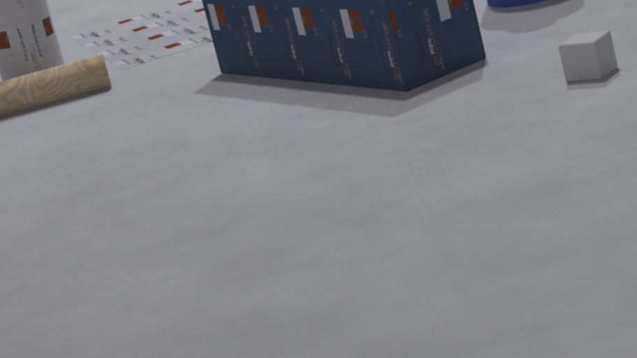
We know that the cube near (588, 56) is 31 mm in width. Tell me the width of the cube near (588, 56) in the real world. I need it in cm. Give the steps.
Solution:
Real size ~ 3.1 cm (from the question)
So the width is 3.1 cm.
